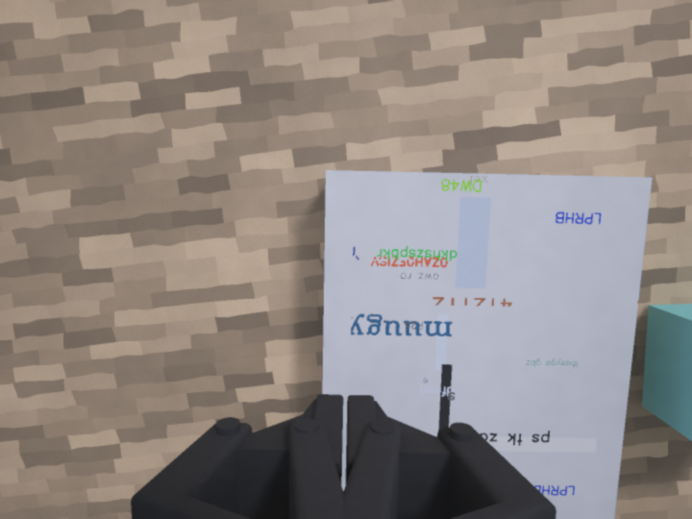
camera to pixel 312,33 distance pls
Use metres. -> 0.231
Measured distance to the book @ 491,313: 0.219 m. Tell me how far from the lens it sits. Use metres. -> 0.219
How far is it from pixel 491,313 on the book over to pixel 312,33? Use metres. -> 0.163
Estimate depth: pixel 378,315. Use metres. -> 0.219
